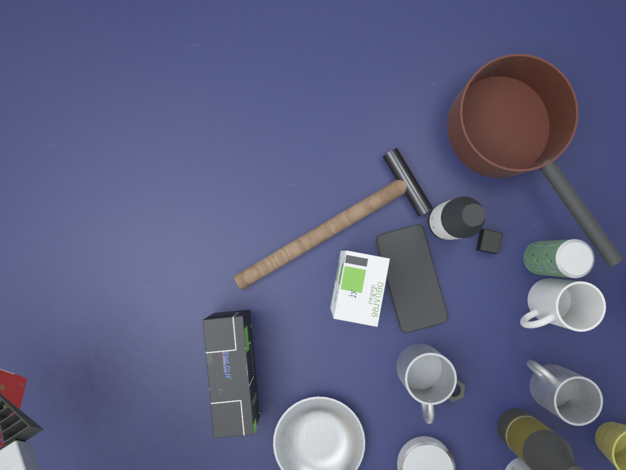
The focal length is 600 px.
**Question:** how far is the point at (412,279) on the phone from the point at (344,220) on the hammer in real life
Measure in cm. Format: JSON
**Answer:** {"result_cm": 14.3}

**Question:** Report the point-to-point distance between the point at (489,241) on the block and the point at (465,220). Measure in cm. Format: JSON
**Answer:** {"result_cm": 15.9}

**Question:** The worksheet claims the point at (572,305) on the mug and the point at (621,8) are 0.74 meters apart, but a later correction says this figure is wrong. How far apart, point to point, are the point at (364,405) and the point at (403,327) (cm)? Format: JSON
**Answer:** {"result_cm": 13.7}

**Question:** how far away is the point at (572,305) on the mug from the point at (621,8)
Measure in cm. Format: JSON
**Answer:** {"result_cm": 48.2}

